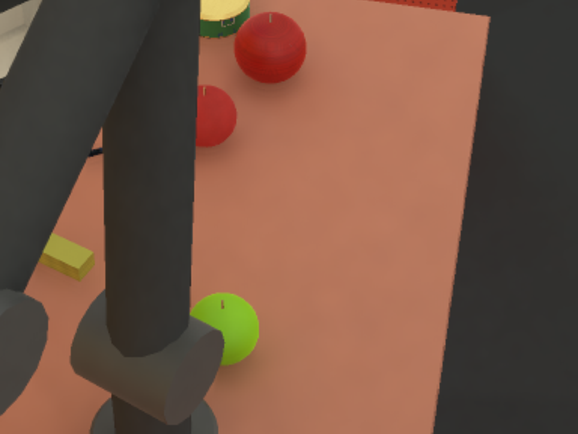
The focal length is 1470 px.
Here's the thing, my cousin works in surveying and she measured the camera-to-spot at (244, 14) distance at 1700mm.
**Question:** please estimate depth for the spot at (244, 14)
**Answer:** 1700mm

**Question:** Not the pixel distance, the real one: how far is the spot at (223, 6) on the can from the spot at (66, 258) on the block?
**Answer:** about 401mm

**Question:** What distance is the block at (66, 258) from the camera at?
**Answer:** about 1446mm

